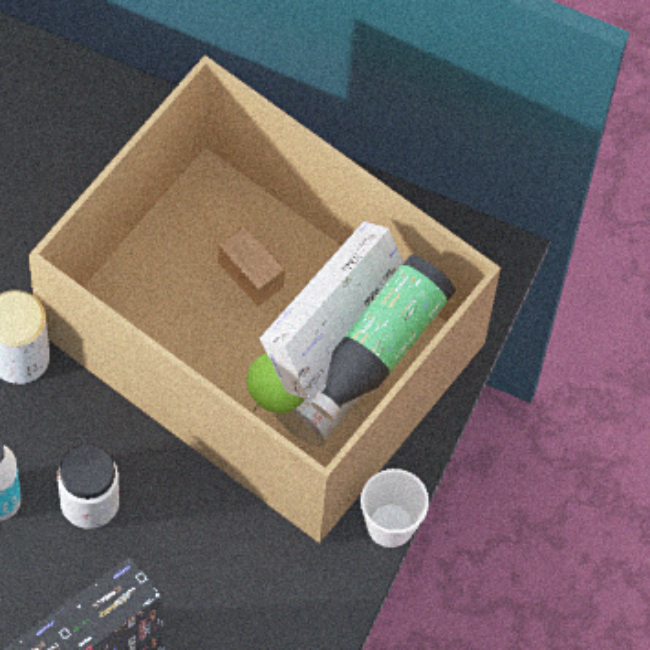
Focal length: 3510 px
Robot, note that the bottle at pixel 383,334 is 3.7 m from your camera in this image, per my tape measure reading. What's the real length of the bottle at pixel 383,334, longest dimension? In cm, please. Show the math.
Depth = 370.0 cm (your figure)
Edges: (320, 413), (437, 267)
Span in pixels = √((437 − 320)² + (413 − 267)²) = 187 px
Actual span = depth × span in pixels ÷ focal length = 370.0 × 187 ÷ 3510 = 19.7 cm
